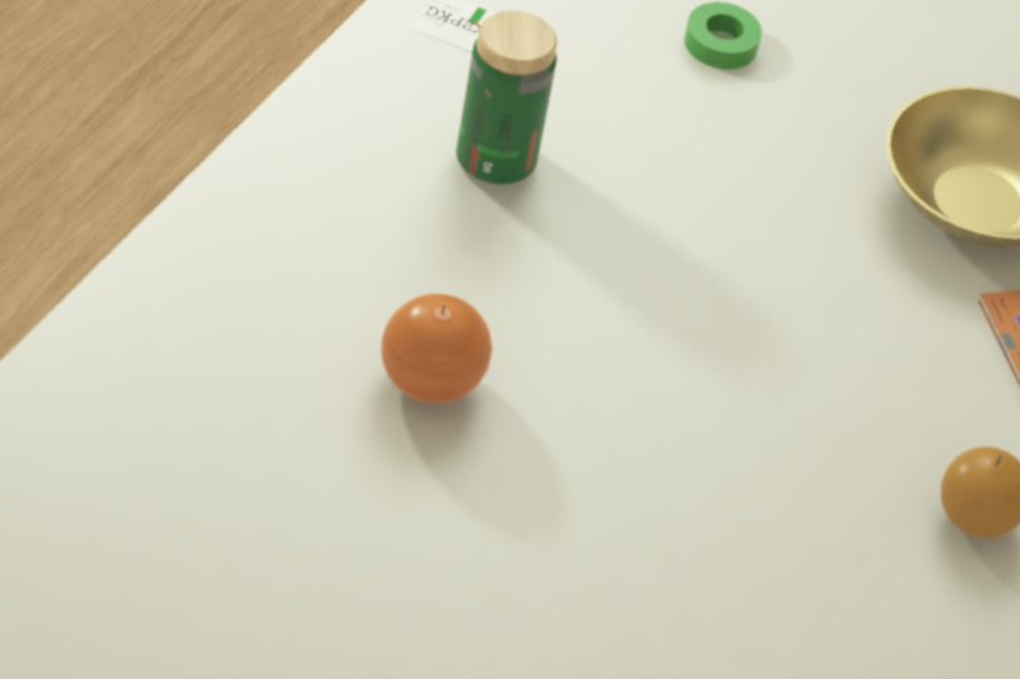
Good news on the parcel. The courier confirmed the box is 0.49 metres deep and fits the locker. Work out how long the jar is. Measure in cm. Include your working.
Depth ≈ 226.2 cm
Endpoints: (493, 183), (521, 11)
Size in the image = √((521 - 493)² + (183 - 11)²) = 174 px
Focal length ≈ 2970 px
Actual size = depth × size in the image / focal length = 226.2 × 174 / 2970 = 13.3 cm
